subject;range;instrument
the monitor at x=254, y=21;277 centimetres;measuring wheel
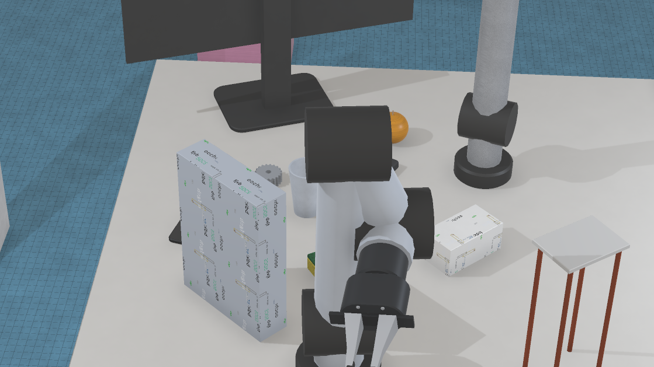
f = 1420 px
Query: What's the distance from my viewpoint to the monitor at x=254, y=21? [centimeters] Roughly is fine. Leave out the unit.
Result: 277
